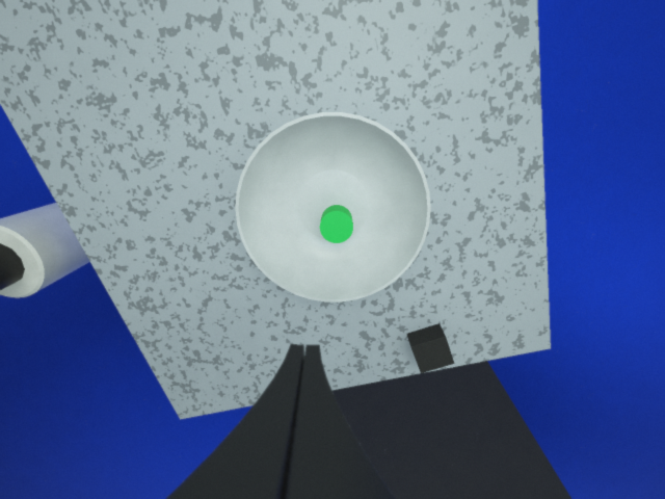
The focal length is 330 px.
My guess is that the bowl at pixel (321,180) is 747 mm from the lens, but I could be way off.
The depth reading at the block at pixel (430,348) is 390 mm.
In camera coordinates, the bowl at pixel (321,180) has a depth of 345 mm.
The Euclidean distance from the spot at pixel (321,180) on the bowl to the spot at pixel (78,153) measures 253 mm.
